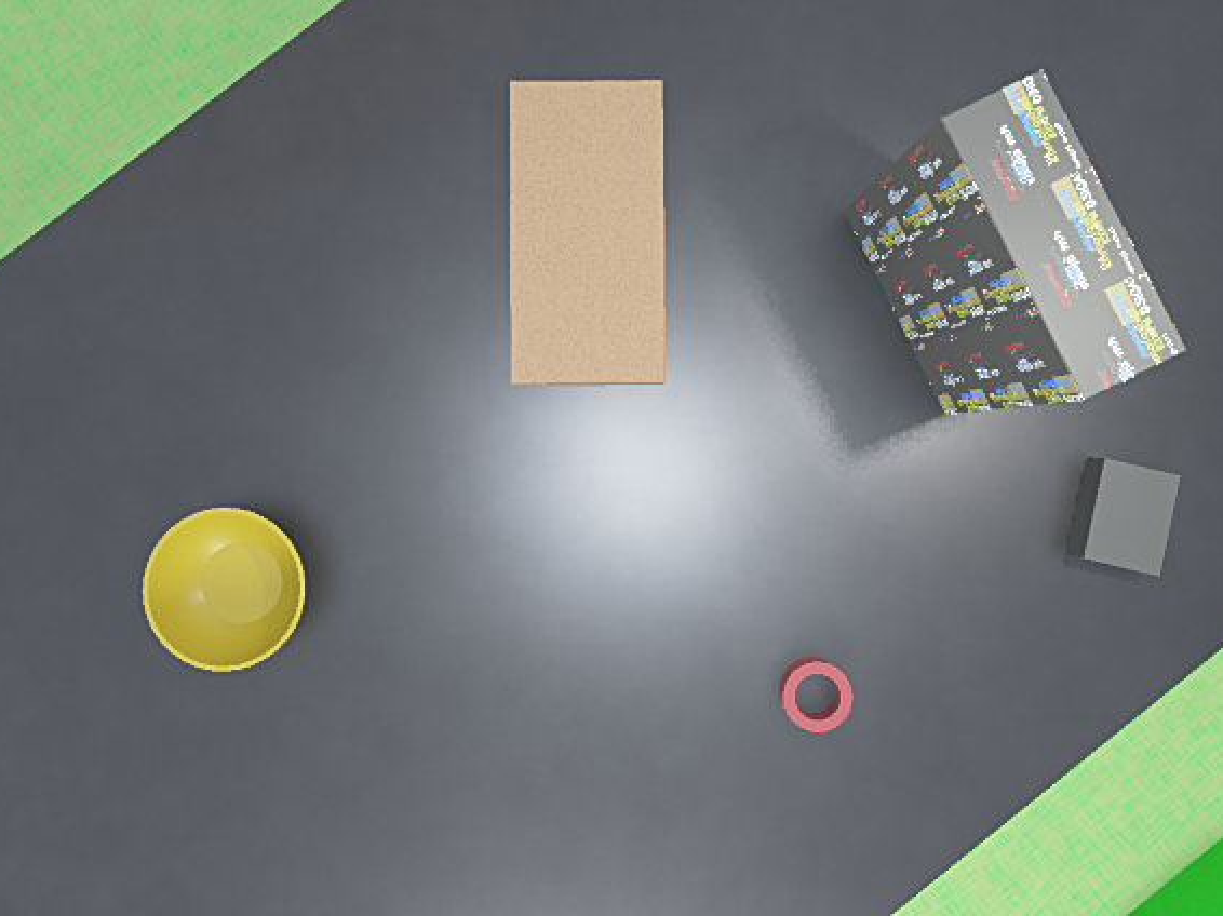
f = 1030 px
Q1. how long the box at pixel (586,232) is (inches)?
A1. 8.4

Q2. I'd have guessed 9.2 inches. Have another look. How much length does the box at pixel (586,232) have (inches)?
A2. 8.4

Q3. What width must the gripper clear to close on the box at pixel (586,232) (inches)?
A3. 4.1

